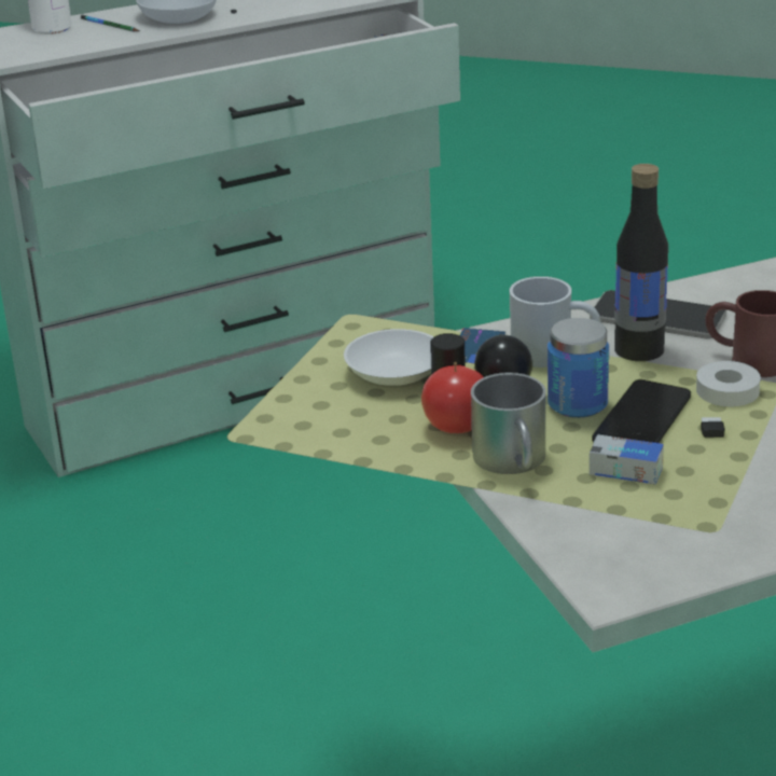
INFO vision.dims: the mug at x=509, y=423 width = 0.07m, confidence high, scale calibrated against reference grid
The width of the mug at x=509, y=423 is 0.07m.
